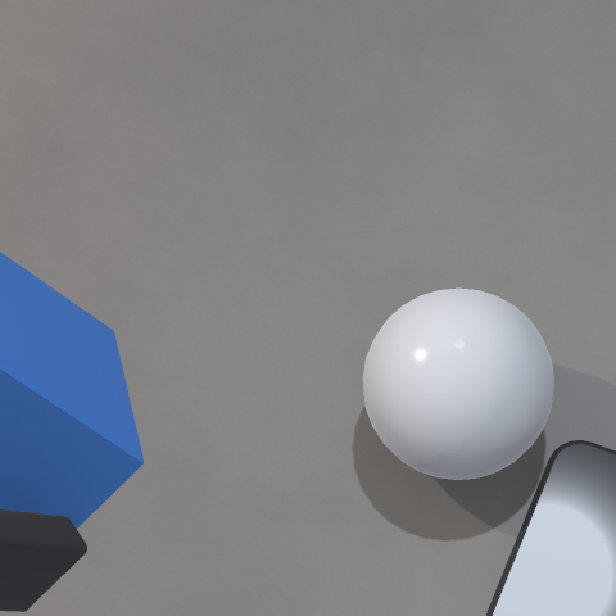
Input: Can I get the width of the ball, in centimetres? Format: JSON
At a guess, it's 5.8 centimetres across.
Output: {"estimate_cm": 5.5}
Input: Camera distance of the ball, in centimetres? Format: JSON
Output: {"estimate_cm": 65}
